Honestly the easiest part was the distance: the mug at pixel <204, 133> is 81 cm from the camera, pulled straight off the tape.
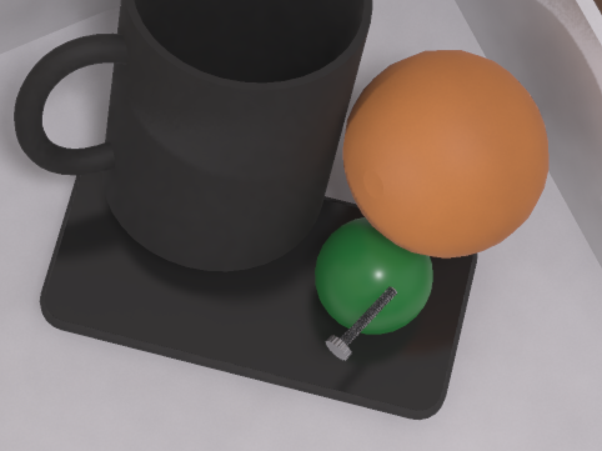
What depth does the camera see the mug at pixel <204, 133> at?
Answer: 81 cm.
